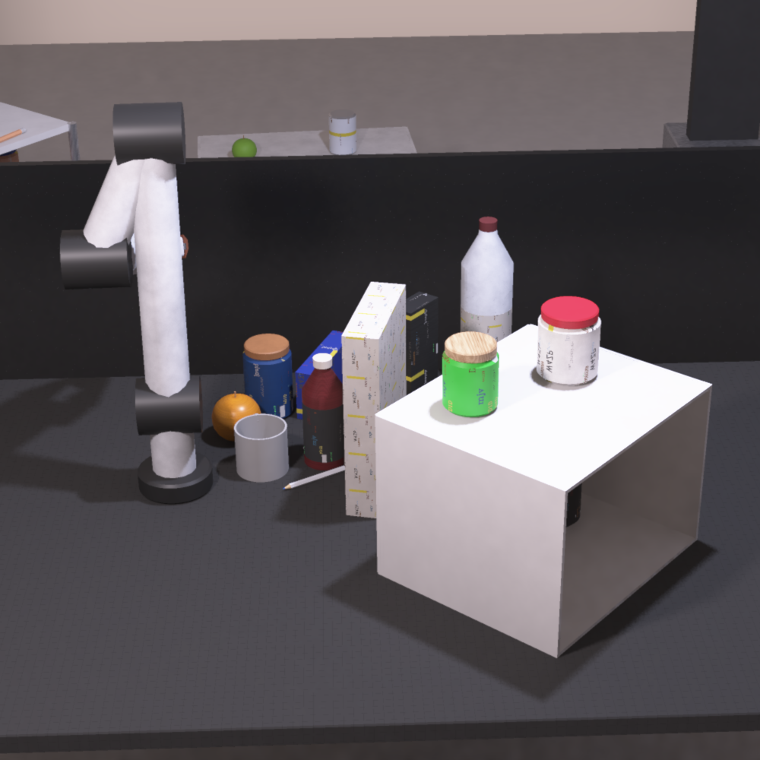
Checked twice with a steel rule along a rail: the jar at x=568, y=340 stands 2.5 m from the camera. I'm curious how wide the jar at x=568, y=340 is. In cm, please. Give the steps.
Distance from the camera = 250.0 cm (your figure)
Edge pixels: (537, 339), (598, 342)
Size in the image = sqrt((598 - 537)^2 + (342 - 339)^2) = 61 px
Focal length ≈ 1610 px
Real size = distance from the camera * size in the image / focal length = 250.0 * 61 / 1610 = 9.5 cm
